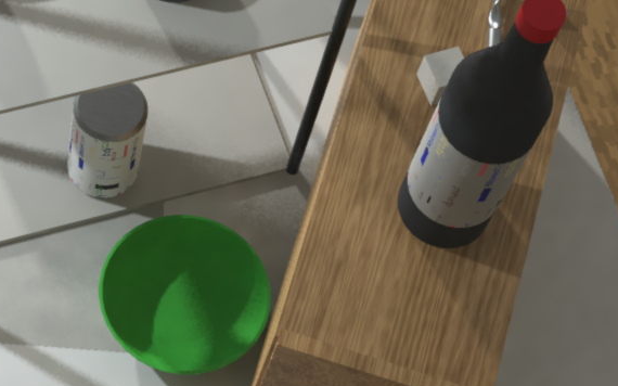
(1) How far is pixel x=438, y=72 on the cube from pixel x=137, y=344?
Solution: Roughly 0.37 metres.
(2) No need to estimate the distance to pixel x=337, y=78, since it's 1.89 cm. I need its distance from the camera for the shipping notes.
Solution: About 1.89 metres, going by the photo. Is 1.89 cm a typo?
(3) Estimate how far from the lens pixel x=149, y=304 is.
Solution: Close to 1.76 metres.
